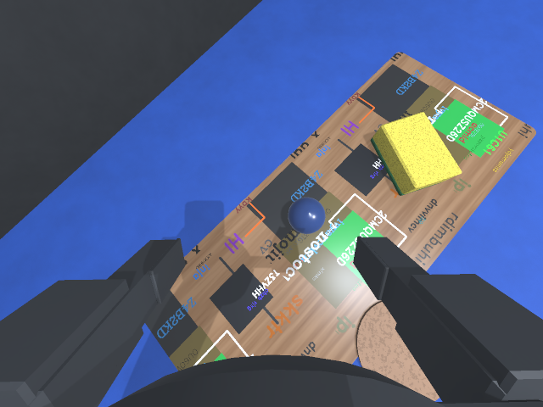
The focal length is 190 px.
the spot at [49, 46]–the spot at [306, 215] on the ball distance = 513 millimetres.
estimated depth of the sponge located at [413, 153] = 219 millimetres.
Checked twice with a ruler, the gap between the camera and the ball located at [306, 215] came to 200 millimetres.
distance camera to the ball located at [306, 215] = 200 millimetres.
